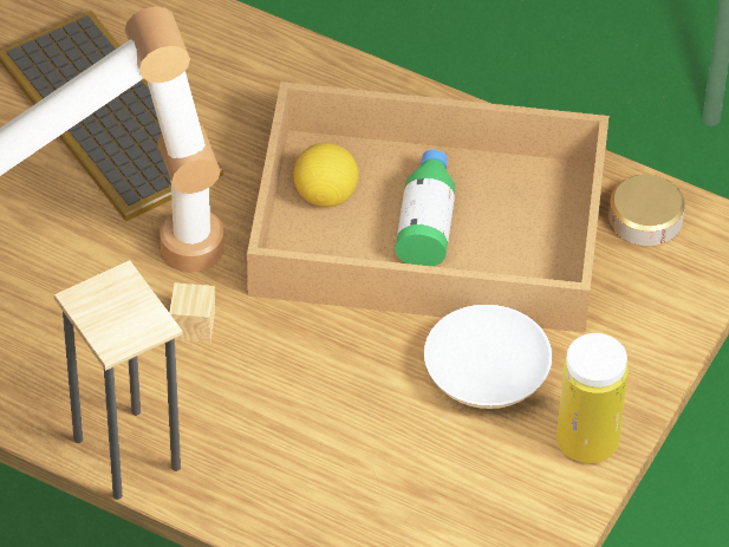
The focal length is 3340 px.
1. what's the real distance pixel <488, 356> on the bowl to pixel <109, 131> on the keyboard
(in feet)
Around 1.8 ft
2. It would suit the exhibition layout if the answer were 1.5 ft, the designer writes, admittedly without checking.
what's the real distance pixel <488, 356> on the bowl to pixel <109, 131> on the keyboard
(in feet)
Around 1.8 ft
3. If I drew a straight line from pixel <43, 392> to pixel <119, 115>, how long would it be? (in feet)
Around 1.3 ft
